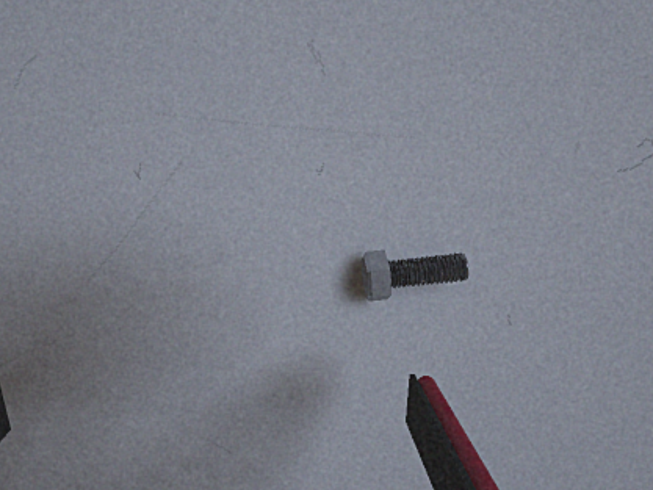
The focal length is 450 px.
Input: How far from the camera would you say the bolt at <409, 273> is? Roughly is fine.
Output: around 5 inches
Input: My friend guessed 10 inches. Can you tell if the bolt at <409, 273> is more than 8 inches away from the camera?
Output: nope
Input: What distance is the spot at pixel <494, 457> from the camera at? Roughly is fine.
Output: around 6 inches
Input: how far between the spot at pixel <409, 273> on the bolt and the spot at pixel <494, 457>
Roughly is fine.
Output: around 3 inches
